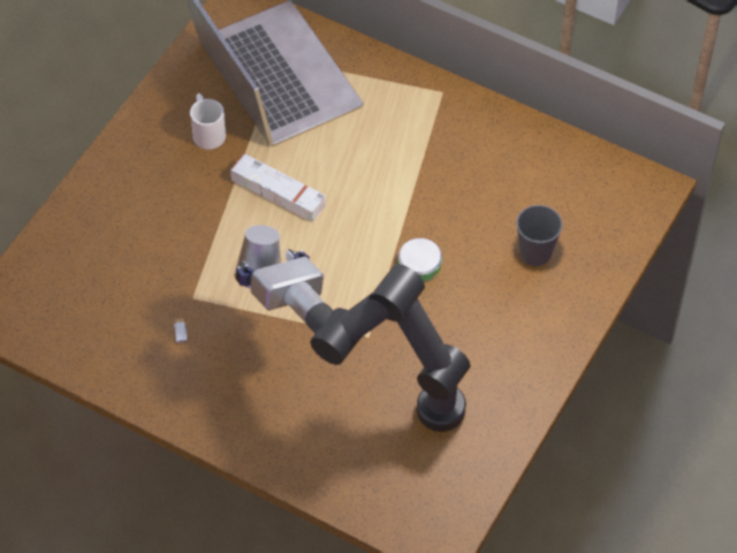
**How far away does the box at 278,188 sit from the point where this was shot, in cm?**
about 422 cm

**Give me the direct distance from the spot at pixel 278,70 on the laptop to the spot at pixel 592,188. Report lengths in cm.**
about 70 cm

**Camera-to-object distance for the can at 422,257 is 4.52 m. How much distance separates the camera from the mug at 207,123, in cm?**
about 476 cm

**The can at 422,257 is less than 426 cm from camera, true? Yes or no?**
no

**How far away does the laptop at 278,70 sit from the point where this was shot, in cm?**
about 483 cm

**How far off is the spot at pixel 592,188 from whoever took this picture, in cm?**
about 467 cm

